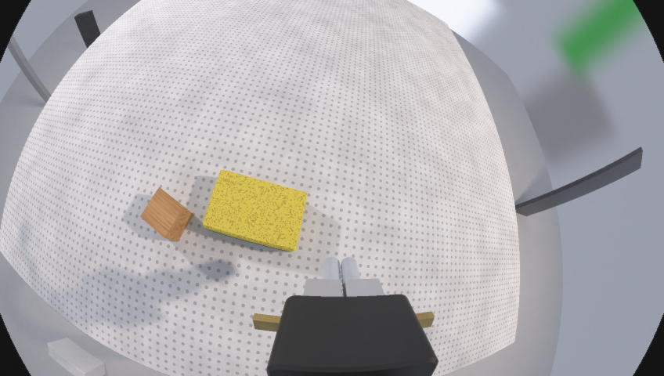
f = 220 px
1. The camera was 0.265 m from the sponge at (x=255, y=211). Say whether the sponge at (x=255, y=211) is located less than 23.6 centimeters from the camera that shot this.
No.
